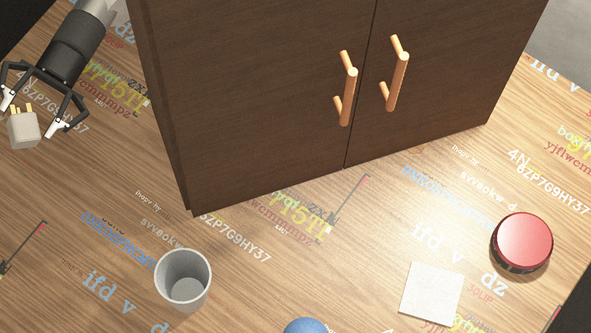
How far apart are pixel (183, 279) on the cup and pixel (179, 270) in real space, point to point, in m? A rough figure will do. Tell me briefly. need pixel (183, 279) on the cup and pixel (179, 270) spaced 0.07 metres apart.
Estimated: 0.03 metres.

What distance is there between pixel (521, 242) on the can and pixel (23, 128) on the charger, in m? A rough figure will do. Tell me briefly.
Close to 0.71 metres.

